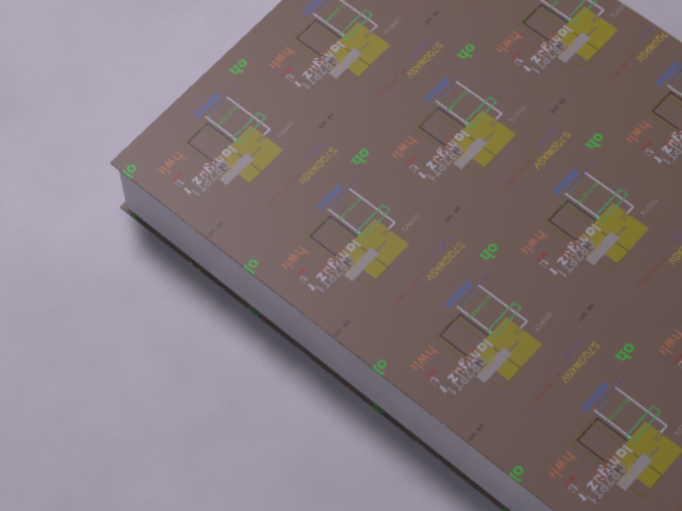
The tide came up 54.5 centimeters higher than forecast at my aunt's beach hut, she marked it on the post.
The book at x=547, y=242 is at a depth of 68.9 centimeters.
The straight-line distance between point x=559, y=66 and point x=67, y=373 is 20.2 centimeters.
